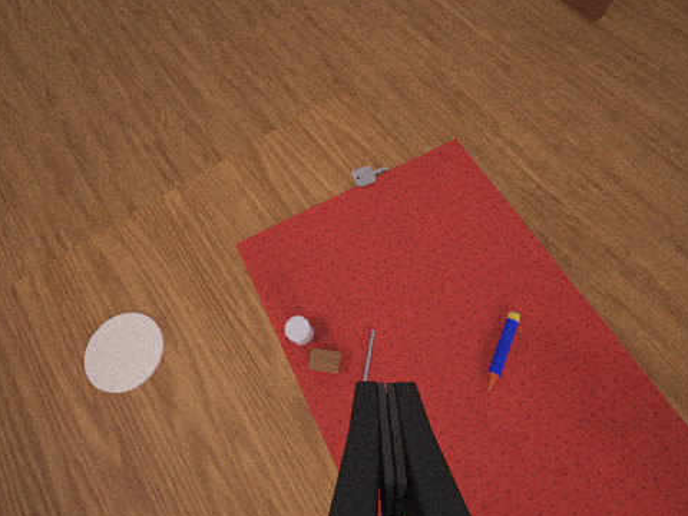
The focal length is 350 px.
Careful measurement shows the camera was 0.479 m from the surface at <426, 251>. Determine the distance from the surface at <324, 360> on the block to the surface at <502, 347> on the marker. 0.214 m
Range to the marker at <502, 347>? 0.417 m
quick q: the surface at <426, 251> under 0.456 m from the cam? no
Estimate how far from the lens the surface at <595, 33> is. 1.711 m
